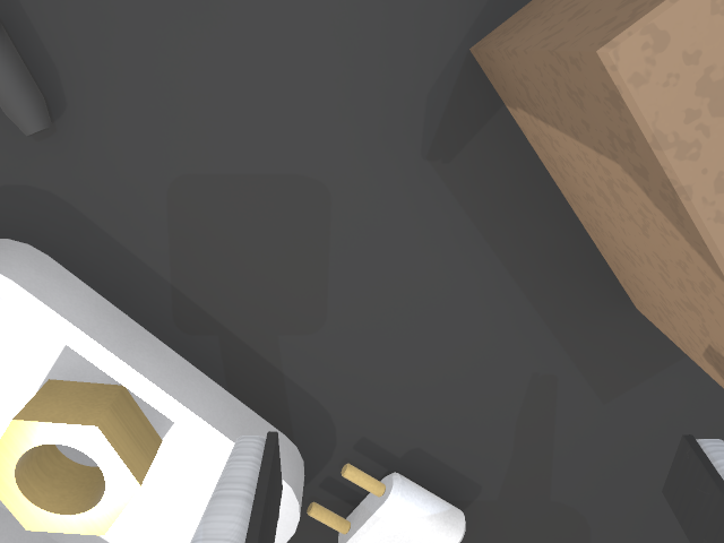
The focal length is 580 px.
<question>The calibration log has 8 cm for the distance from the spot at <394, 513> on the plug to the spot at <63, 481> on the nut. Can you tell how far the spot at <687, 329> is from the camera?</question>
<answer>9.9 cm</answer>
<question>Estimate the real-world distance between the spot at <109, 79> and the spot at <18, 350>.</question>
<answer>6.6 cm</answer>
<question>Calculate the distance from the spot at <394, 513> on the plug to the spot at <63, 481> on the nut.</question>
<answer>8 cm</answer>
